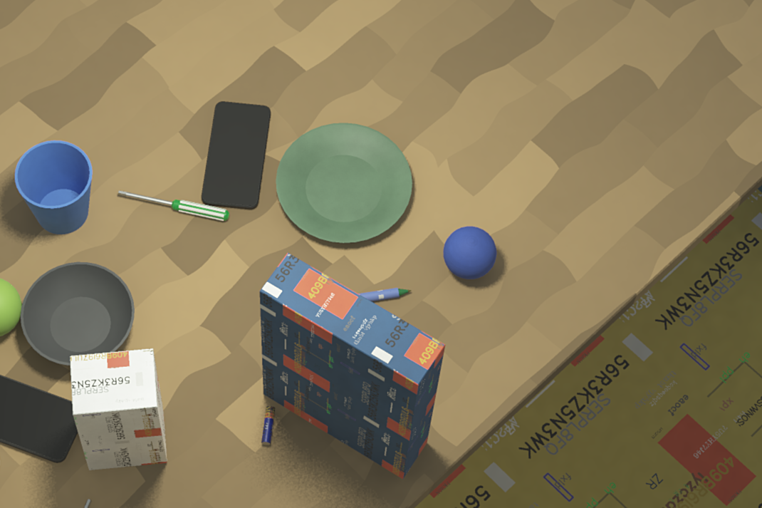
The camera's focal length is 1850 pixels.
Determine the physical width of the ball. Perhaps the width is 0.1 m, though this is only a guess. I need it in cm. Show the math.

Distance from the camera ≈ 216.6 cm
Edges: (443, 252), (496, 252)
Apparent size = 496 - 443 = 53 px
True size = distance from the camera · apparent size / focal length = 216.6 · 53 / 1850 = 6.2 cm
